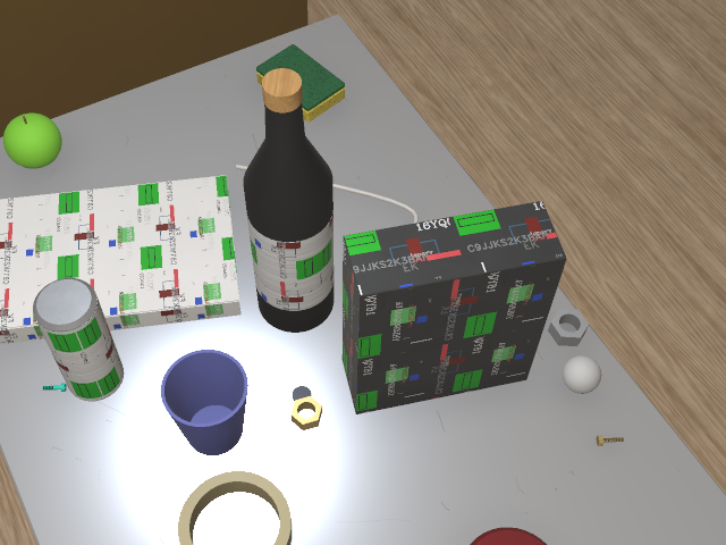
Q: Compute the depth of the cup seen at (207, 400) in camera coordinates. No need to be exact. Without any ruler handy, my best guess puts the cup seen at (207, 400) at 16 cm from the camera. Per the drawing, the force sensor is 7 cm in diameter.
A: 91 cm.
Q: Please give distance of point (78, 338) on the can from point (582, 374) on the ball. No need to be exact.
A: 45 cm.
